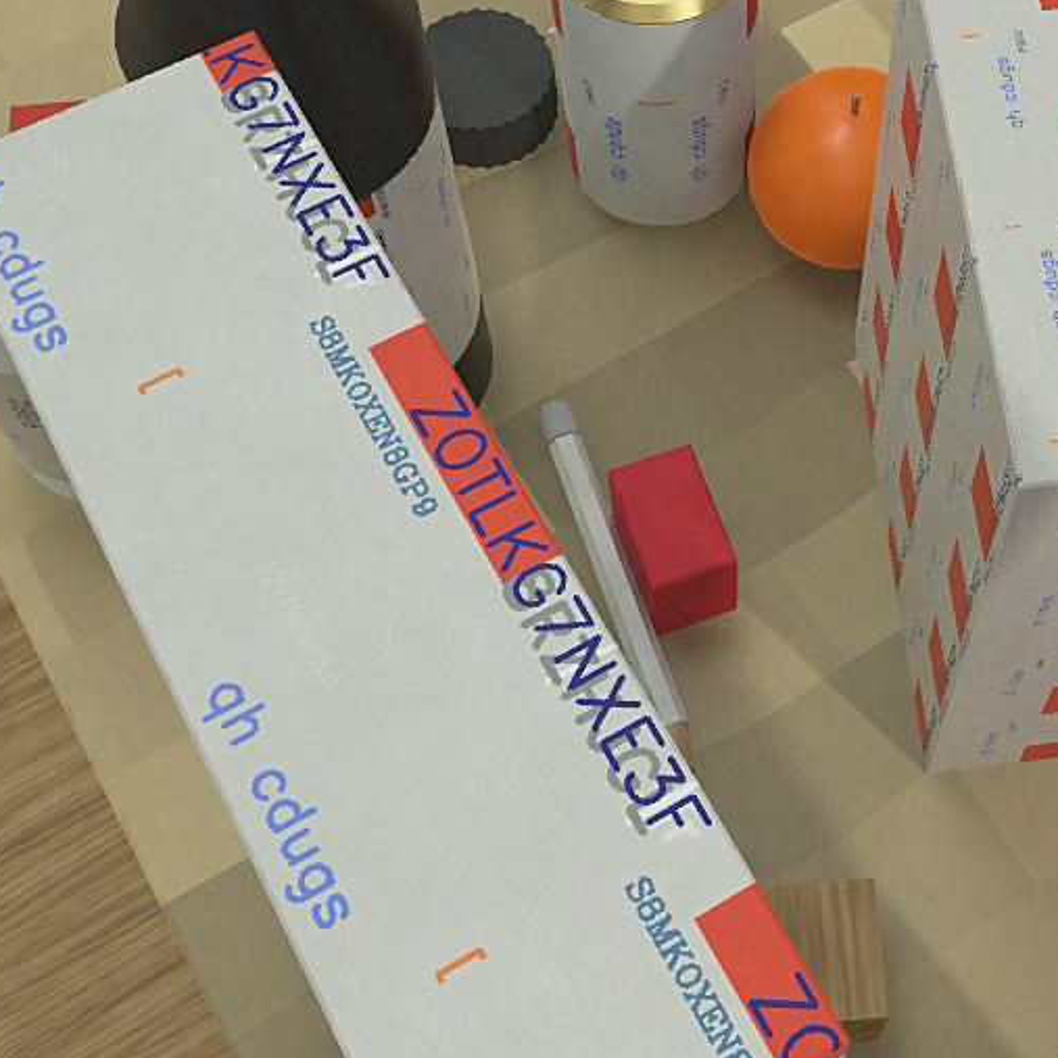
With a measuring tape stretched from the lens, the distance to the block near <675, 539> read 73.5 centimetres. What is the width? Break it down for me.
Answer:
Distance ≈ 73.5 cm, as given
Edges: (626, 556), (720, 521)
Apparent size = √((720 − 626)² + (556 − 521)²) = 100 px
Focal length ≈ 1930 px
Physical size = distance × apparent size / focal length = 73.5 × 100 / 1930 = 3.8 cm
